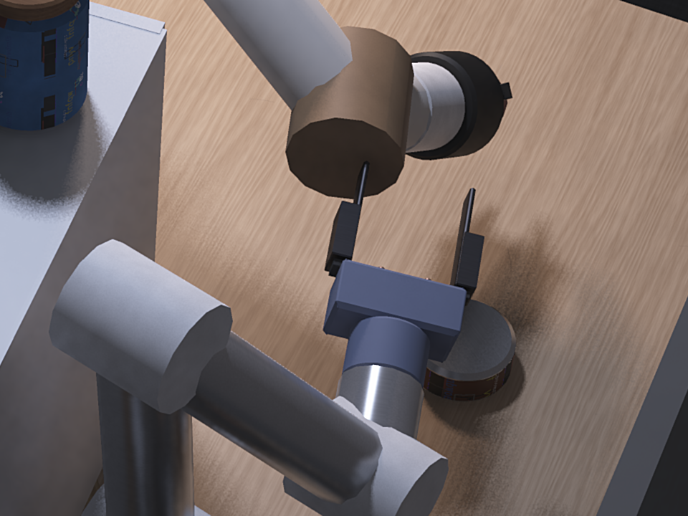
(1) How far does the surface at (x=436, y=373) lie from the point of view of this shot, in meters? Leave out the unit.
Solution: 2.34
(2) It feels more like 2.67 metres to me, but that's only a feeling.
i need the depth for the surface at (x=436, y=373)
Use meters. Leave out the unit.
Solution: 2.34
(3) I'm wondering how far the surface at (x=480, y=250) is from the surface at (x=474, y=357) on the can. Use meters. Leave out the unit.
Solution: 0.24
